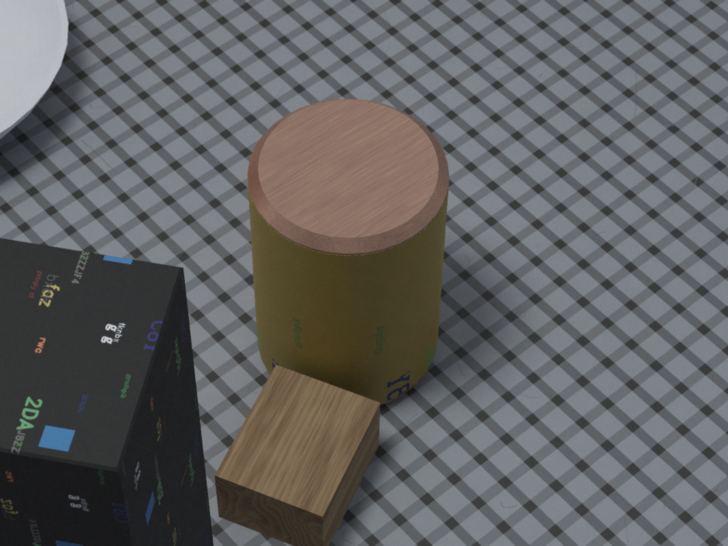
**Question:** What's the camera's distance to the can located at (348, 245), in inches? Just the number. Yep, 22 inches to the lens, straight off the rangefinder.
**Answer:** 22

